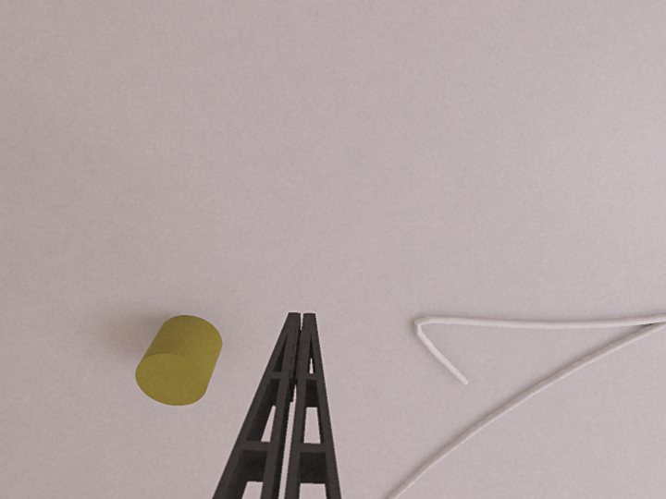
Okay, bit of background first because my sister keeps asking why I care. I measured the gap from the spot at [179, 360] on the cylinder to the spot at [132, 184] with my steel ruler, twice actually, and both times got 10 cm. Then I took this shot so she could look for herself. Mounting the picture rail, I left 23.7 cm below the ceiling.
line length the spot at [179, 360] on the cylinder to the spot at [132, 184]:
10 cm.
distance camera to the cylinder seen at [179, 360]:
22.8 cm.
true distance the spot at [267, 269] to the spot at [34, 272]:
13.9 cm.
